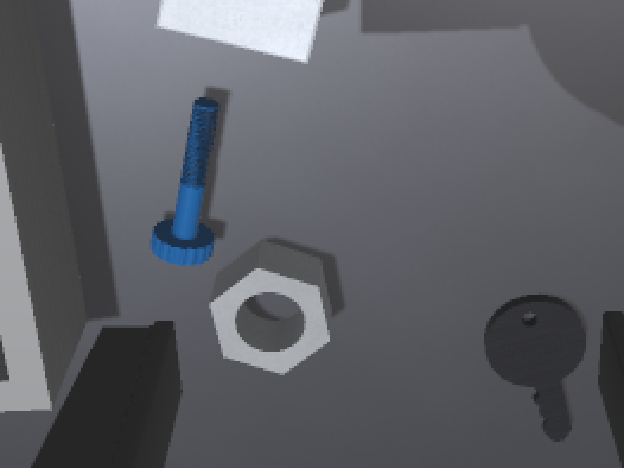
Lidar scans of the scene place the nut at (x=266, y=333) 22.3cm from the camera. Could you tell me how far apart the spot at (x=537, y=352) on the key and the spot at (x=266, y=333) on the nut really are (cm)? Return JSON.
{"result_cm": 5.4}
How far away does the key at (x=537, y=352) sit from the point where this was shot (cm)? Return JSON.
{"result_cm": 22.6}
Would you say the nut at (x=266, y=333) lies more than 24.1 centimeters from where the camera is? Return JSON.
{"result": false}
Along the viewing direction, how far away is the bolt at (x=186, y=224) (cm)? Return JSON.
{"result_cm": 20.9}
